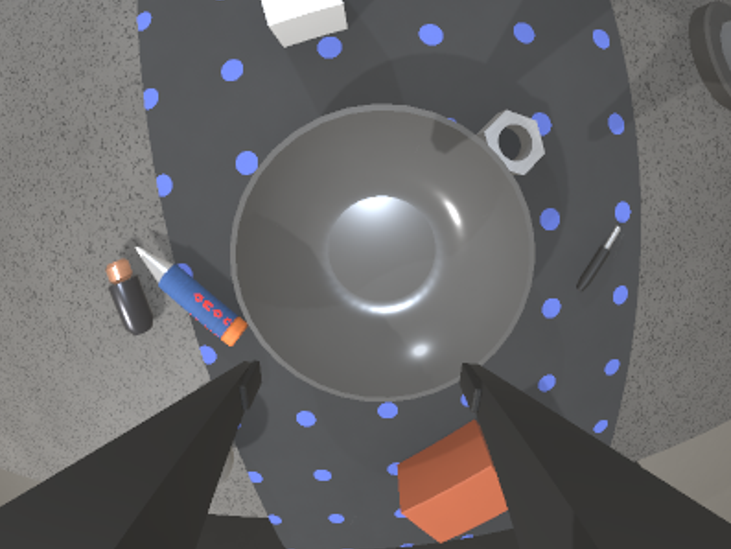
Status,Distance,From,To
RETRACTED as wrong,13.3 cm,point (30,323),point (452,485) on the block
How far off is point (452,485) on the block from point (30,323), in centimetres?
36.6

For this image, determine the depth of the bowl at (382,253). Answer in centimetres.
21.5

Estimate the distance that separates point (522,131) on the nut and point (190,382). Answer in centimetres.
27.4

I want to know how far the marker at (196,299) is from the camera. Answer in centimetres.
21

